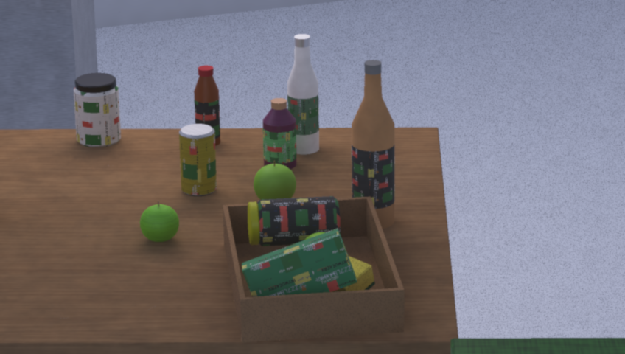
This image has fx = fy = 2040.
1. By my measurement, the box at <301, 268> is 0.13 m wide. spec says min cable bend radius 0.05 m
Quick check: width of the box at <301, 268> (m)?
0.13 m
